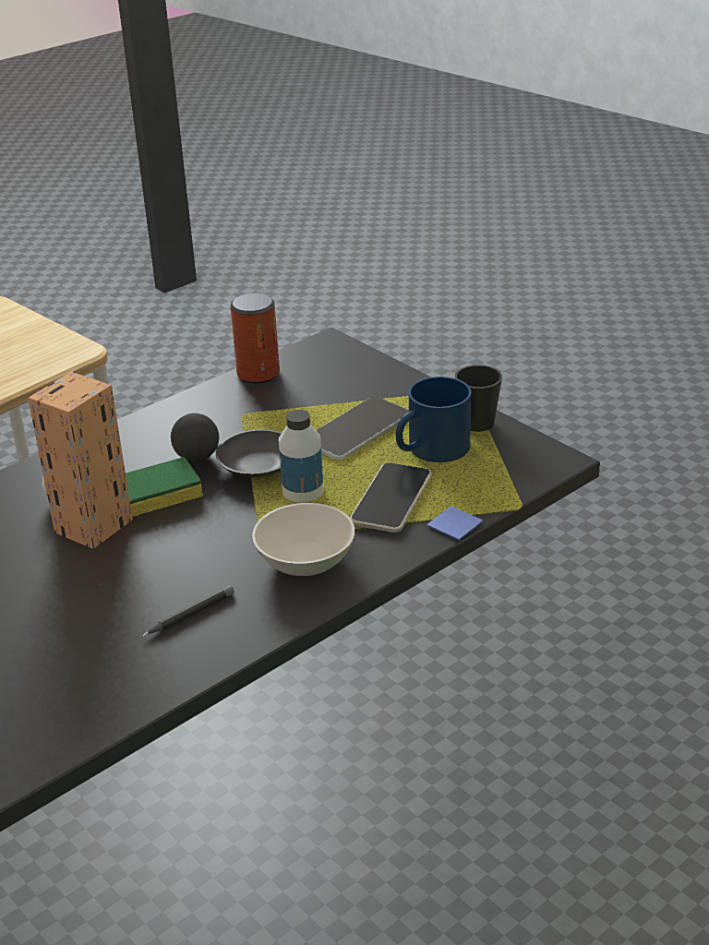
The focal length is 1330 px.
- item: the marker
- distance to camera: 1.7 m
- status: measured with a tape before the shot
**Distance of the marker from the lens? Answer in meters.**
1.7 m.

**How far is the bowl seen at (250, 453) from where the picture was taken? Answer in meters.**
Approx. 2.01 m.

